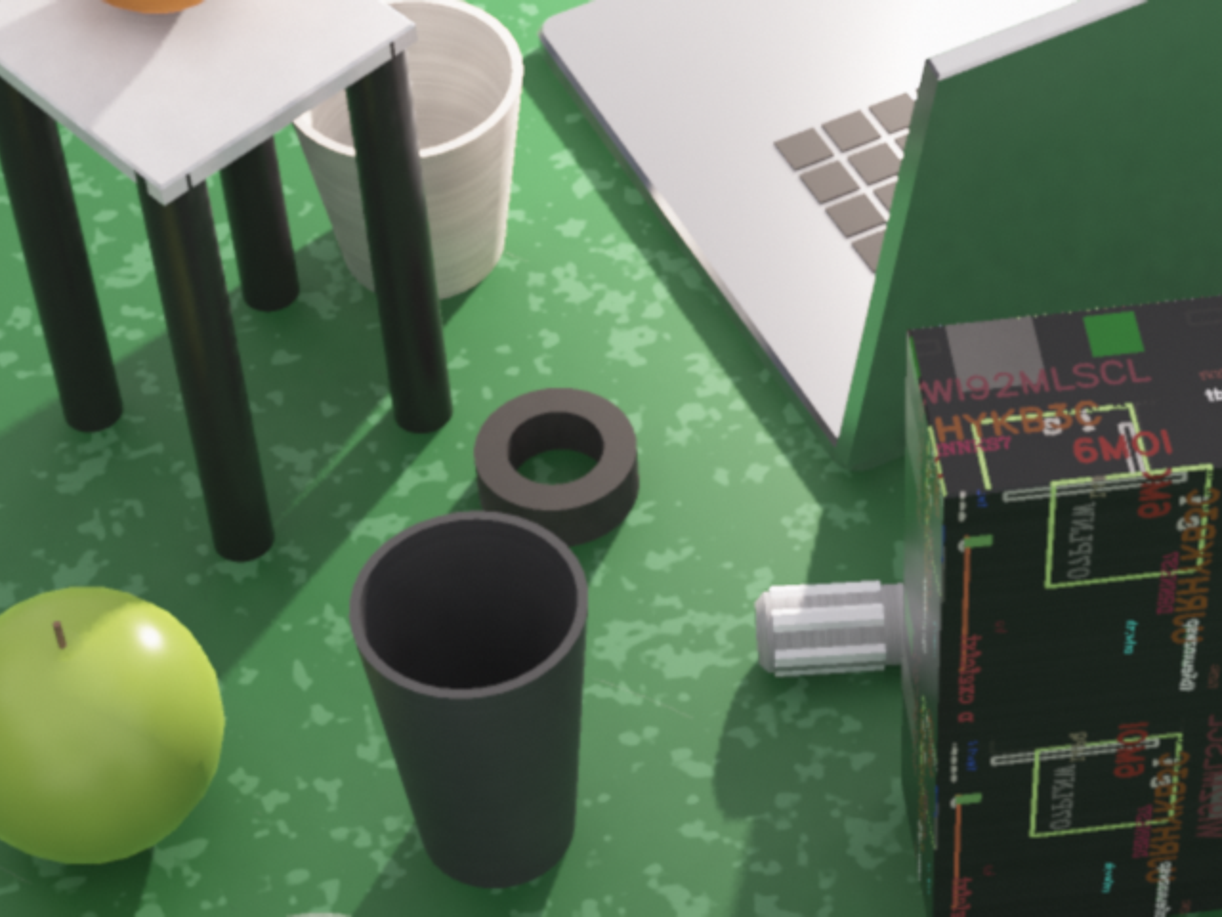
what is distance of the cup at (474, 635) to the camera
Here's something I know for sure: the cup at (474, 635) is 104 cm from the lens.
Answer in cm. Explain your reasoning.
Distance from the camera ≈ 104.0 cm (given)
No estimate is needed, so the answer is 104.0 cm.
